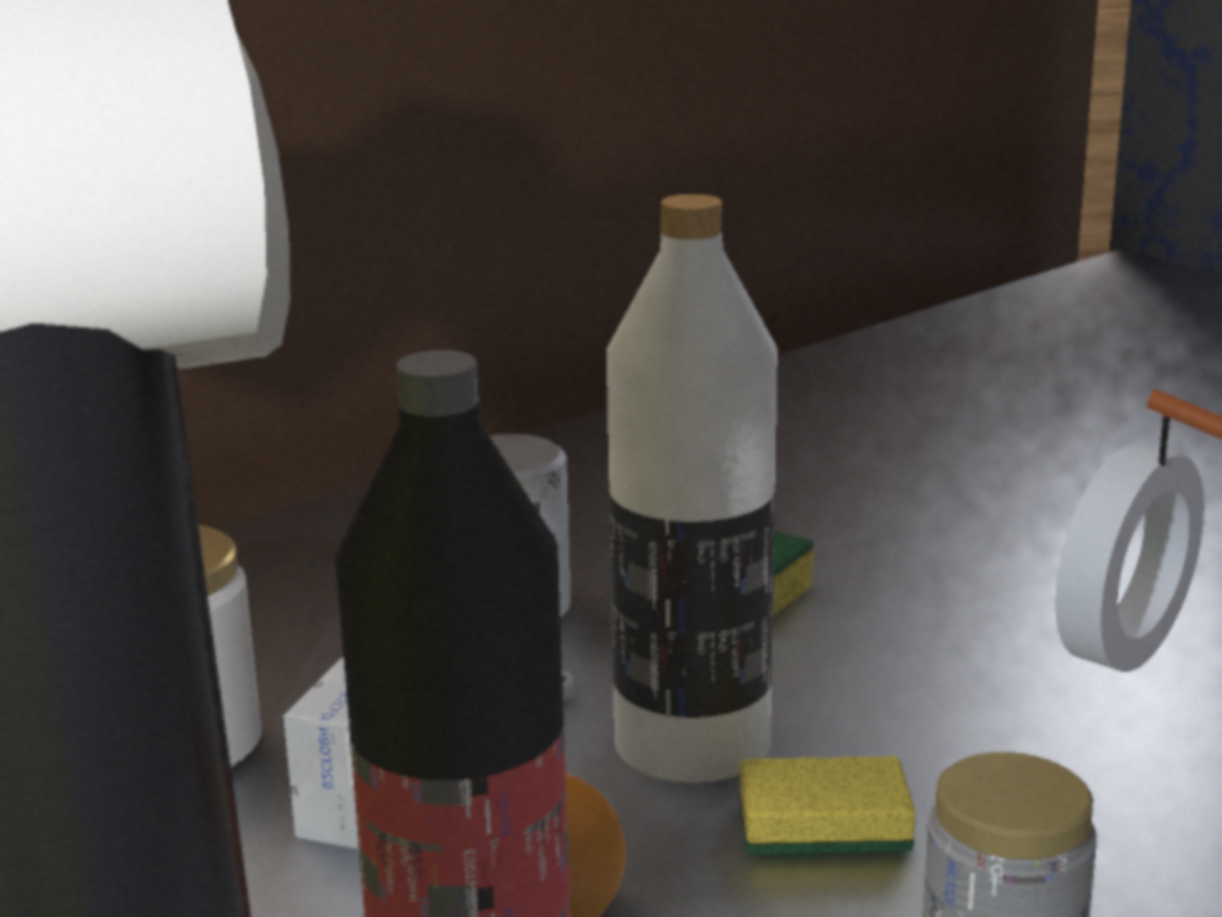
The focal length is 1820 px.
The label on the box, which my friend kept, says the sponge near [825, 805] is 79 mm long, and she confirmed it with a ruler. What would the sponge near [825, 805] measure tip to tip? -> 79 mm.
